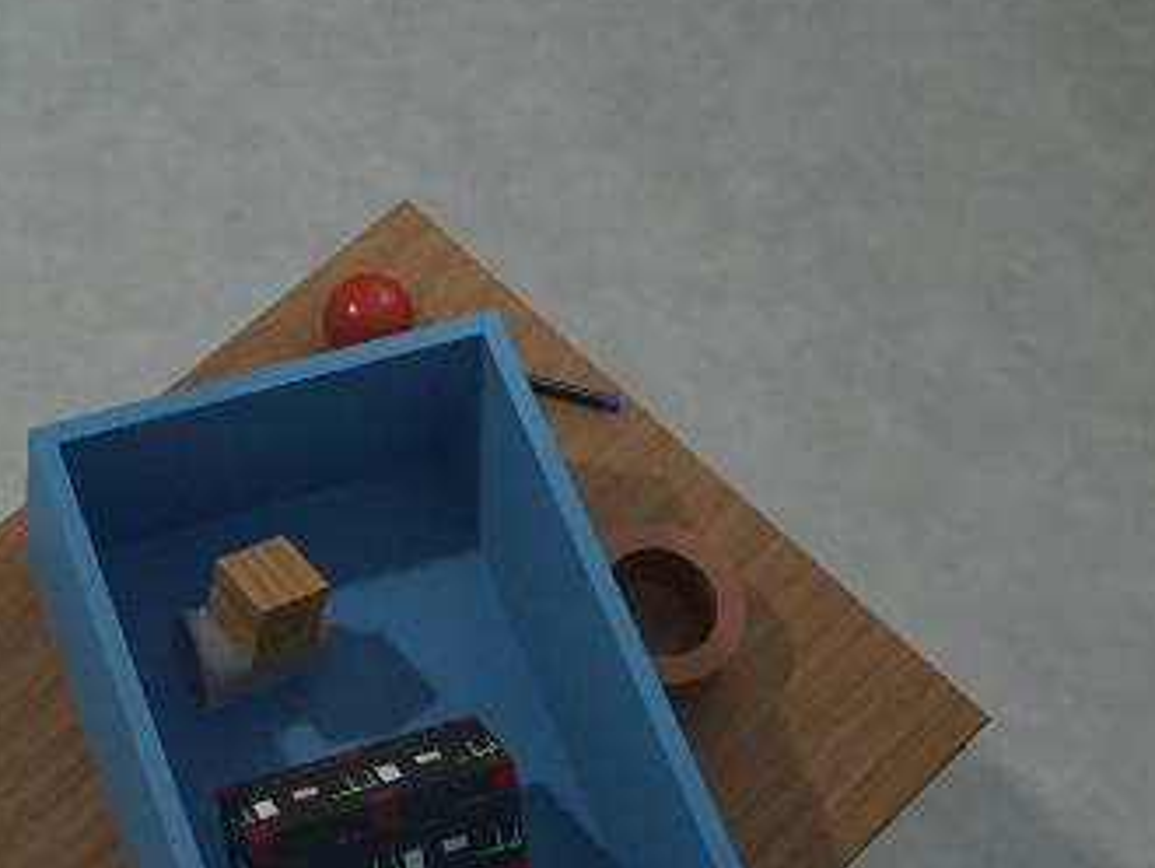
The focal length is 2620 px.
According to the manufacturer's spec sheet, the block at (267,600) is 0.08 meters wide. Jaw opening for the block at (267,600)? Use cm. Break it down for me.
True size: about 8.0 cm (as stated)
Answer: 8.0 cm
